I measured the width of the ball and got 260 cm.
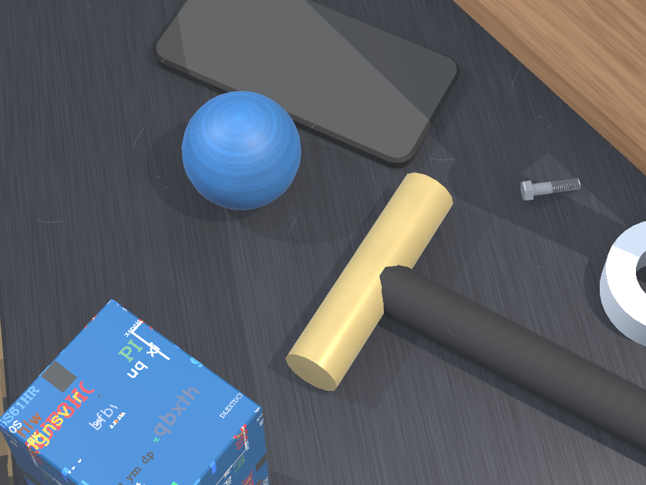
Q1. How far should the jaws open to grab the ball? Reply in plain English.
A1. Roughly 5.5 cm. The 260 cm figure must have the wrong number or unit.

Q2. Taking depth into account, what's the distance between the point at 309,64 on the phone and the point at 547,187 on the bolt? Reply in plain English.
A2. roughly 13.8 cm

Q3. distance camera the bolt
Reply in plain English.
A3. I'd estimate 71.4 cm.

